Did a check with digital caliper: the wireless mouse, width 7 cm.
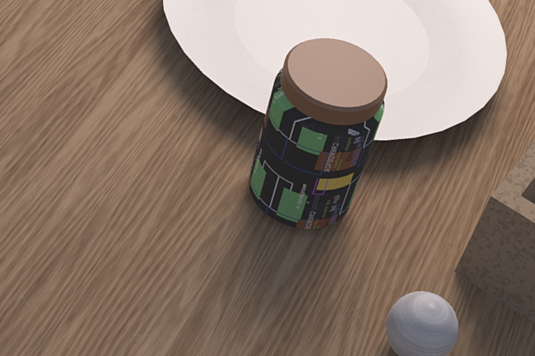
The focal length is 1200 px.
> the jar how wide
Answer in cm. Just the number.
6.7
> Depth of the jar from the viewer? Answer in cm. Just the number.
70.5
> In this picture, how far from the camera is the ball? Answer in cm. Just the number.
68.9
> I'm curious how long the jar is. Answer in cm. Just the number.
12.4
